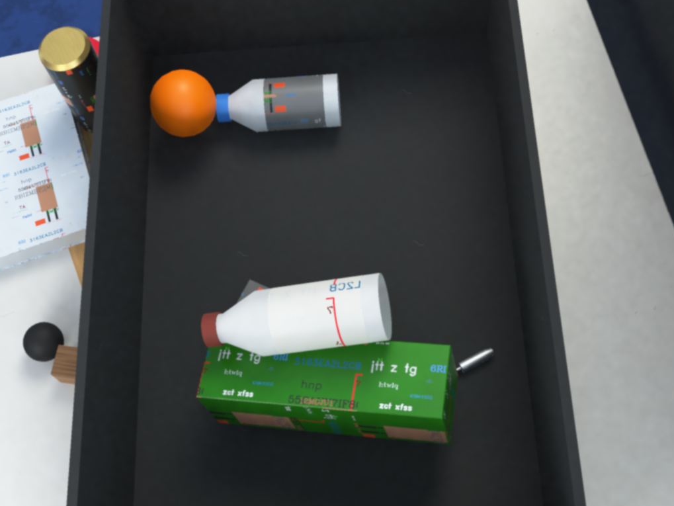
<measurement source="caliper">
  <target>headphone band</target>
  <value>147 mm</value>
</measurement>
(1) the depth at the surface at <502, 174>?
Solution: 1038 mm
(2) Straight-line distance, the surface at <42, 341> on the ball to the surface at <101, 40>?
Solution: 298 mm
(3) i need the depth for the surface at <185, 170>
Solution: 1066 mm
